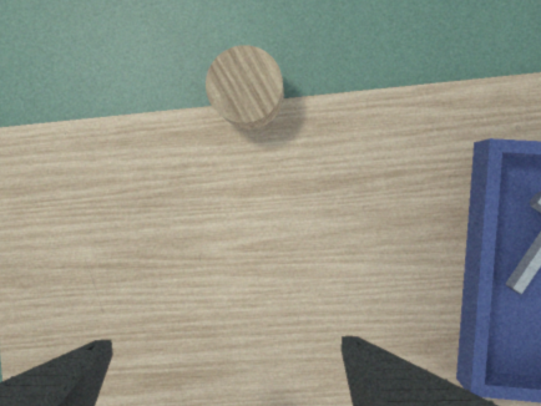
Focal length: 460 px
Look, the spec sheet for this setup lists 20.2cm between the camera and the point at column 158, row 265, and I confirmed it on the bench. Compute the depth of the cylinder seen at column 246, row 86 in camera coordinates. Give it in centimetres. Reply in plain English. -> The distance from the camera to the cylinder seen at column 246, row 86 is 17.6cm.
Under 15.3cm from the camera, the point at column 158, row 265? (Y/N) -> N
